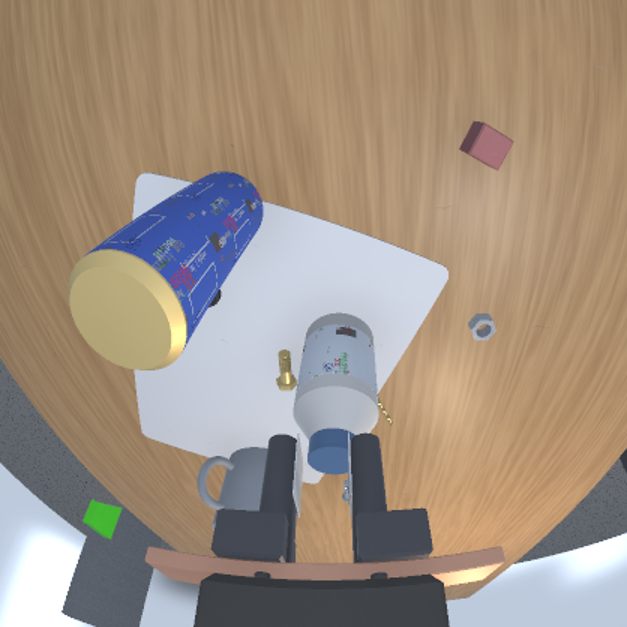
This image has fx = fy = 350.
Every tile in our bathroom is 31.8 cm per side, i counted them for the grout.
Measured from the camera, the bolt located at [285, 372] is 28.4 cm away.
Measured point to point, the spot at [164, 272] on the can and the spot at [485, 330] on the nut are 23.9 cm apart.
